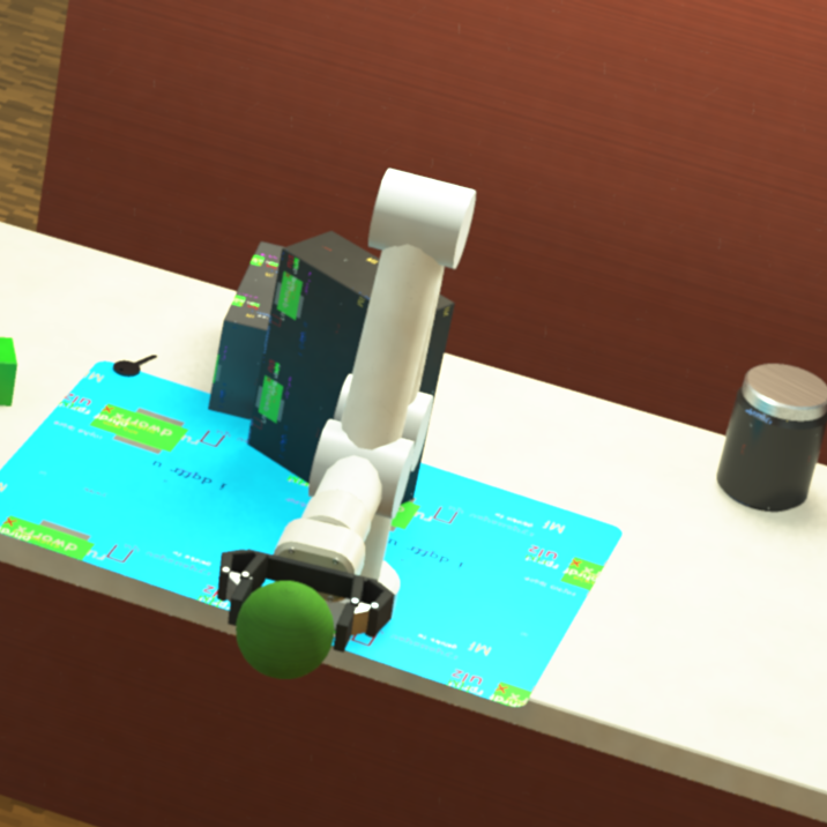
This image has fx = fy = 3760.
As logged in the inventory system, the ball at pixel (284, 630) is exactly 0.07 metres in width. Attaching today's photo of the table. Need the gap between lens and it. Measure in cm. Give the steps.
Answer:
True size = 7.0 cm (your figure)
Endpoints: (236, 630), (334, 630)
Size in the image = 334 - 236 = 98 px
Distance = focal length * true size / size in the image = 3760 * 7.0 / 98 = 268.6 cm
